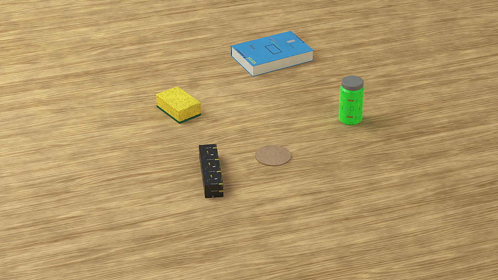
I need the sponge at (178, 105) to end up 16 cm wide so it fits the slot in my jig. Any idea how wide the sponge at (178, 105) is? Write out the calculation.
Depth ≈ 297.9 cm
Endpoints: (169, 116), (187, 93)
Size in pixels = sqrt((187 - 169)^2 + (116 - 93)^2) = 29 px
Focal length ≈ 1120 px
True size = depth * size in pixels / focal length = 297.9 * 29 / 1120 = 7.7 cm
